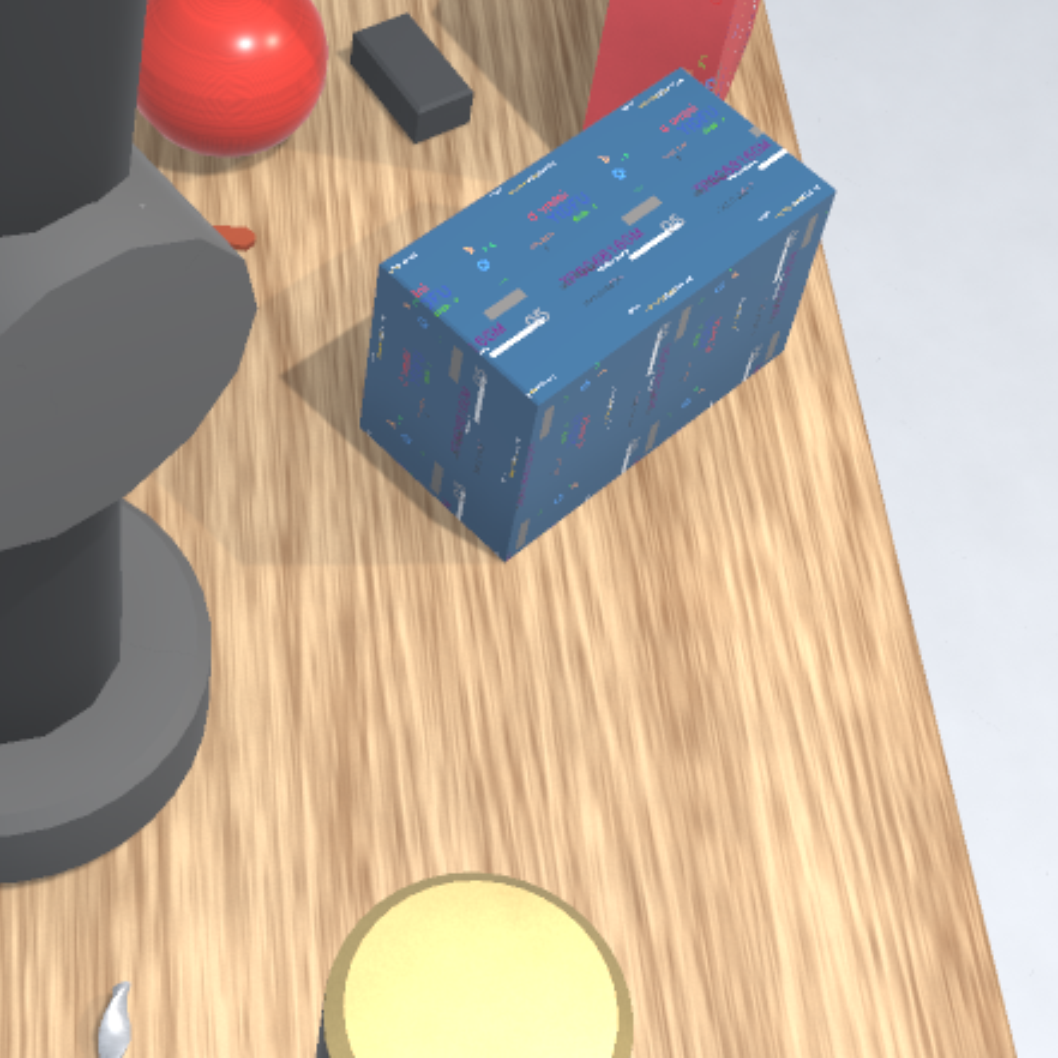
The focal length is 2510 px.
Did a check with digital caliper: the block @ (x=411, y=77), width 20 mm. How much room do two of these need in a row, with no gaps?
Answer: 40 mm.
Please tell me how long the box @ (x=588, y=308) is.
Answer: 118 mm.
